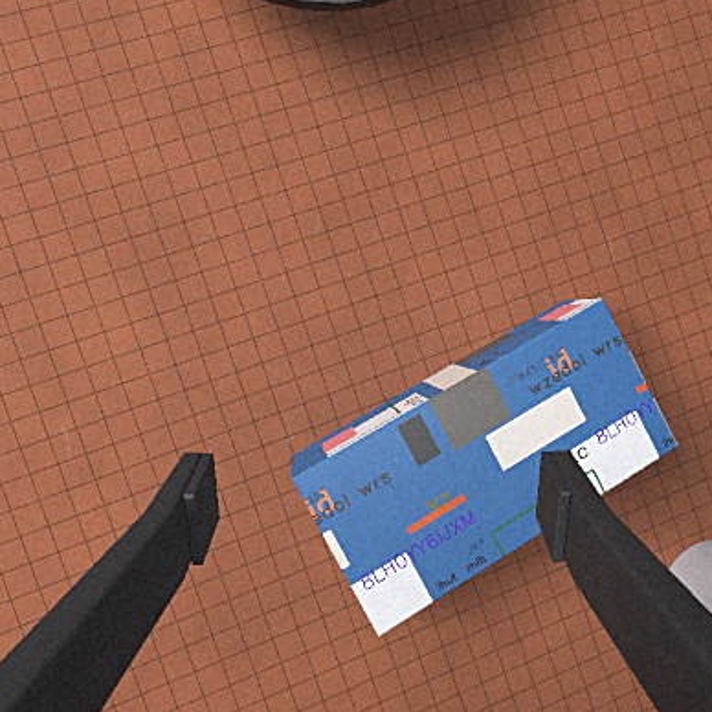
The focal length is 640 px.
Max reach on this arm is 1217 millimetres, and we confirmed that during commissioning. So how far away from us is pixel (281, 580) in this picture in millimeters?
261
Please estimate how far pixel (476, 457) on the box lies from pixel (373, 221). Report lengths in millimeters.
102
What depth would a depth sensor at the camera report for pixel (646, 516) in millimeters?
279
